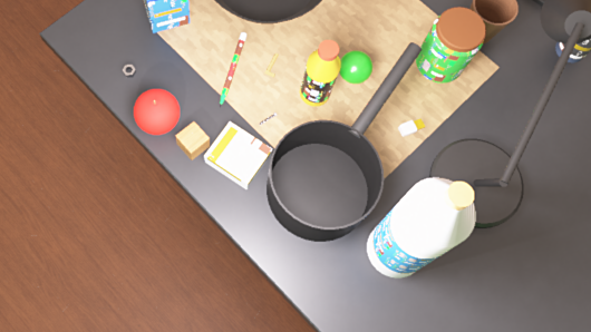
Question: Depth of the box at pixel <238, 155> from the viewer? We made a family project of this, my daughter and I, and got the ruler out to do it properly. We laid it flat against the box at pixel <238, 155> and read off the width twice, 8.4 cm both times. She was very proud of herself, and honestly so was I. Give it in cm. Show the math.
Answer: Real size ≈ 8.4 cm (as stated)
Endpoints: (216, 140), (260, 170)
Size in pixels = √((260 − 216)² + (170 − 140)²) = 53 px
Focal length ≈ 690 px
Depth = focal length × real size / size in pixels = 690 × 8.4 / 53 = 109.4 cm
